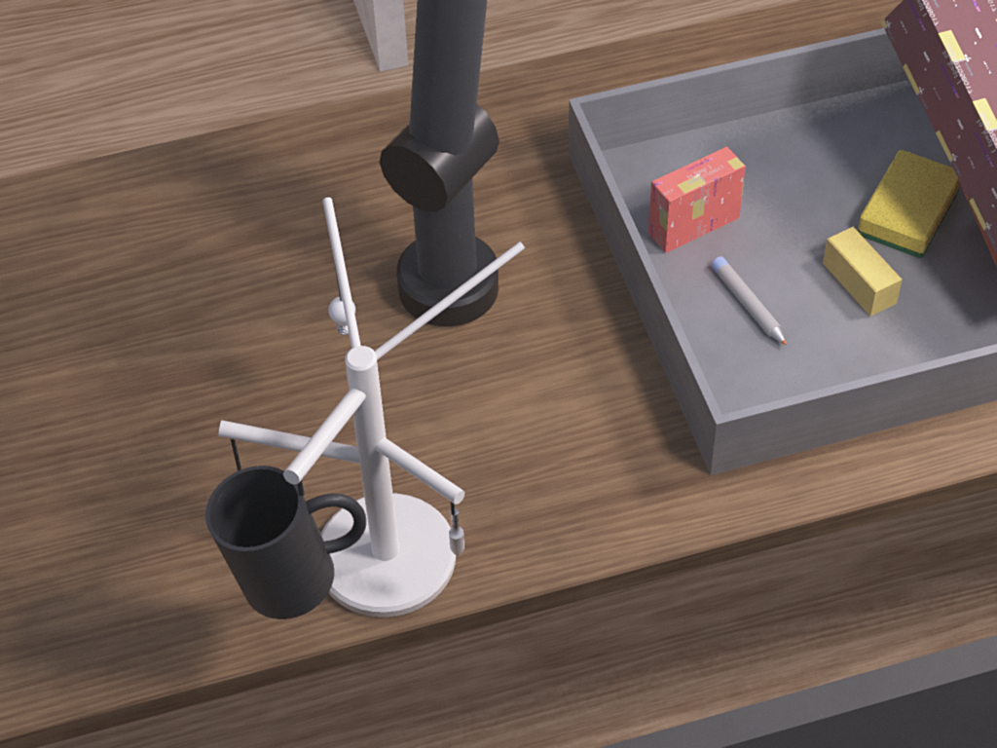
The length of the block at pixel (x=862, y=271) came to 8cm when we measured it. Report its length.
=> 8cm.
